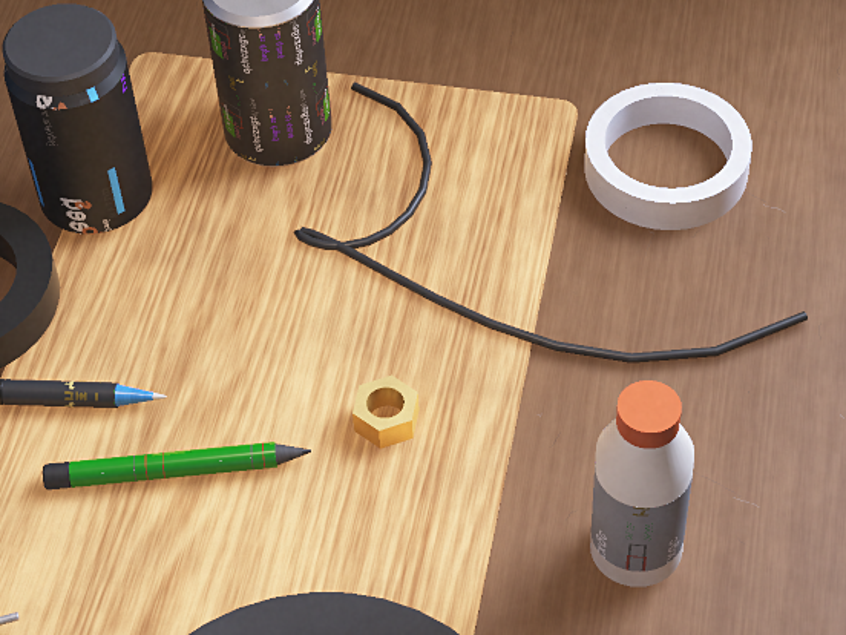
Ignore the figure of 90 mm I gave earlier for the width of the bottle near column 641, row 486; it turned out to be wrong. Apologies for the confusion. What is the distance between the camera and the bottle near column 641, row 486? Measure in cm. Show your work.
Physical size ≈ 4.6 cm
Endpoints: (595, 478), (691, 488)
Size in pixels = sqrt((691 - 595)^2 + (488 - 478)^2) = 97 px
Focal length ≈ 1920 px
Depth = focal length * physical size / size in pixels = 1920 * 4.6 / 97 = 91.1 cm
